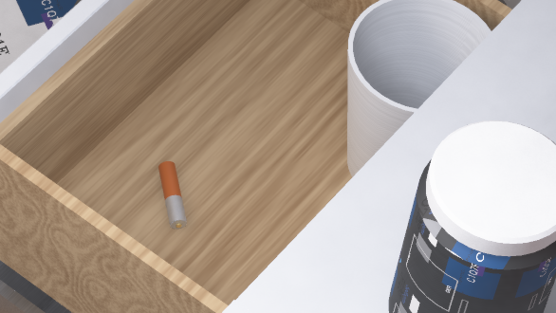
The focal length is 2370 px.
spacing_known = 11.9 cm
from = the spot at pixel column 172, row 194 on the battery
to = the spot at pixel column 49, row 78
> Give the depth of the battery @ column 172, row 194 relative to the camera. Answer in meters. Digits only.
1.432
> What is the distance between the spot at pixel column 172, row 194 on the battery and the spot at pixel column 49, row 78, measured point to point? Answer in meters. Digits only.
0.119
